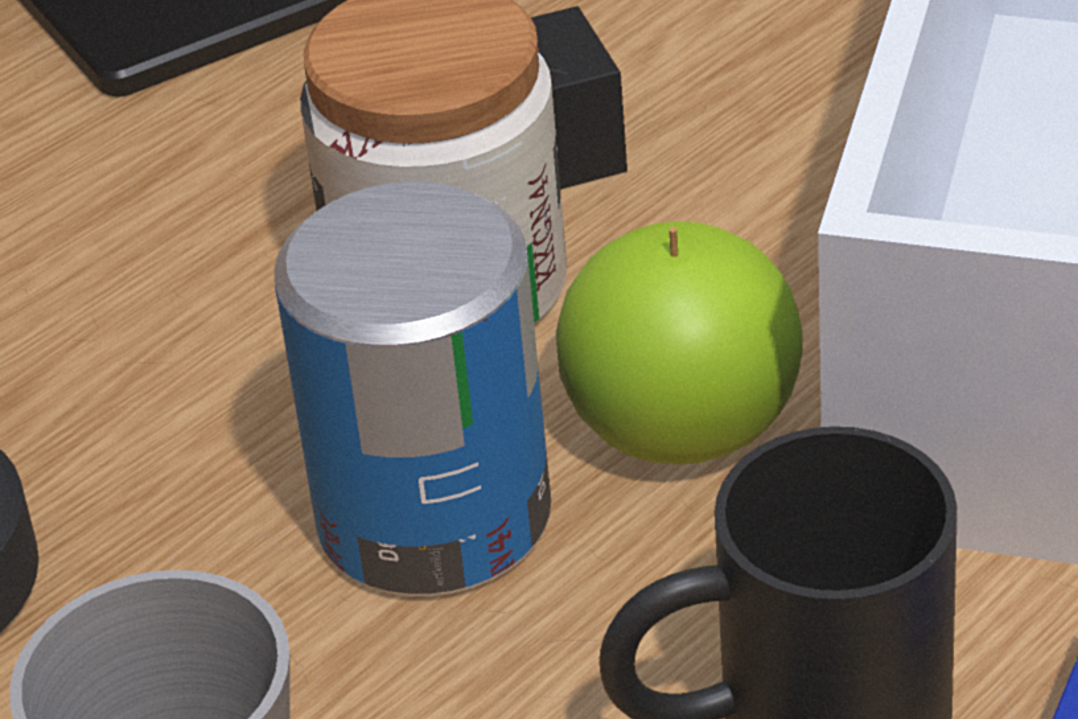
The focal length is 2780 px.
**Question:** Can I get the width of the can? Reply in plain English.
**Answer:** Roughly 7.2 cm.

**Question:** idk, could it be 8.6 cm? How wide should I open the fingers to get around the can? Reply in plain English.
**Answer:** Roughly 7.2 cm.

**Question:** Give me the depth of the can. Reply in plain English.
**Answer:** About 79.8 cm from the camera.

